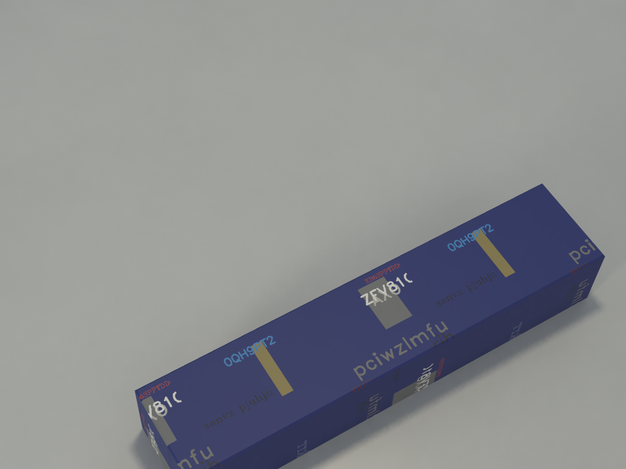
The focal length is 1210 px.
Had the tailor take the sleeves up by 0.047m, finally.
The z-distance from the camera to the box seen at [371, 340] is 0.472m.
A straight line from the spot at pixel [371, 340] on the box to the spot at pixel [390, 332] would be 0.008m long.
